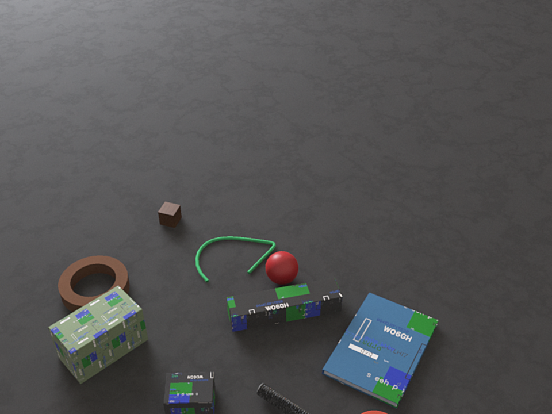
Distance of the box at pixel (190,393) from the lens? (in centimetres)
95.3 centimeters
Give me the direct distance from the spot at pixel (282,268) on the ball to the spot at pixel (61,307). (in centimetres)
37.3 centimeters
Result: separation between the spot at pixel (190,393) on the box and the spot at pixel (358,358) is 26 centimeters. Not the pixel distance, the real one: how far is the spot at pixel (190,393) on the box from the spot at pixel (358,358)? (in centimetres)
26 centimeters
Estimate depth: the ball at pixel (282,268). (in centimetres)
111.5 centimeters
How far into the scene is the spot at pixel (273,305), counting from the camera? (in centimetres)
107 centimeters
